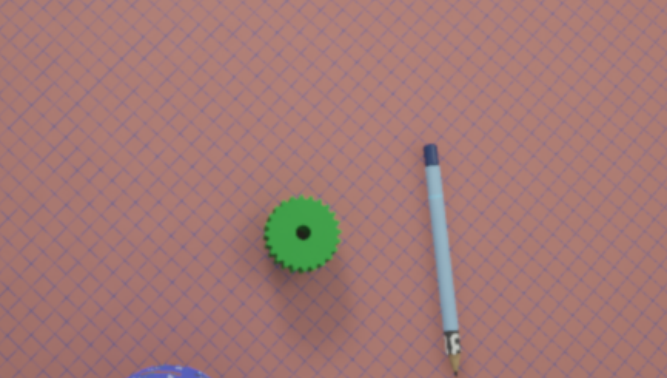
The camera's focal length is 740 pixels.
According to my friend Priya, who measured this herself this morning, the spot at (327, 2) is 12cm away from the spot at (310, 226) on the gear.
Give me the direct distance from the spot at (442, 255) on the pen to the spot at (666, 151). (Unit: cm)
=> 13cm
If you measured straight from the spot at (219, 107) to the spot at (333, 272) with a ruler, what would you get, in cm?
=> 10cm
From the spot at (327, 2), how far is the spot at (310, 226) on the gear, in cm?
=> 12cm
